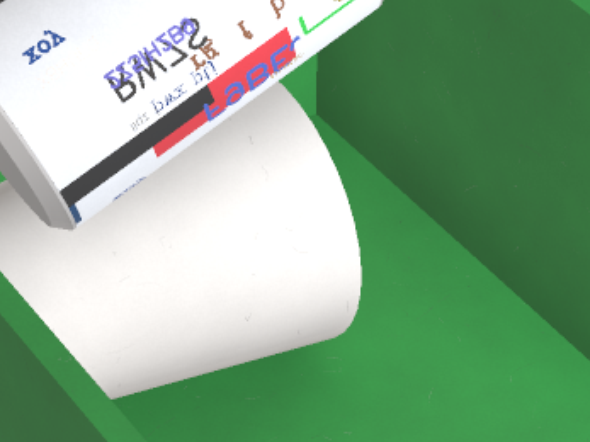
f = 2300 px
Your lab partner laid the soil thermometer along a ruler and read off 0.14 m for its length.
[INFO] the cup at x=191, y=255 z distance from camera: 0.63 m.
